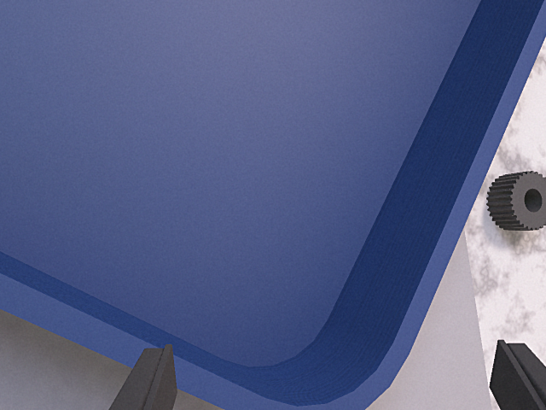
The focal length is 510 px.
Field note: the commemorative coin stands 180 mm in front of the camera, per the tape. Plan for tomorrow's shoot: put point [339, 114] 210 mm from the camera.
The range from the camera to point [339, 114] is 226 mm.
